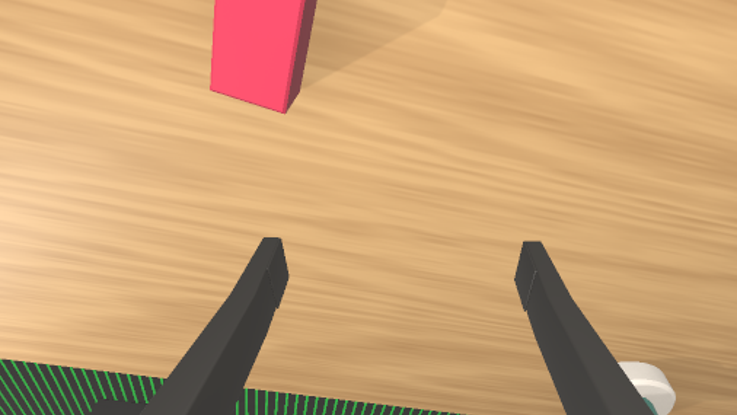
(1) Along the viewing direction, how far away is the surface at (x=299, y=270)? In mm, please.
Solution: 283 millimeters, roughly.
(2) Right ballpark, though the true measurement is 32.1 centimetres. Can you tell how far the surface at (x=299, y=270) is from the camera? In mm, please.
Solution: Depth: 321 millimeters.
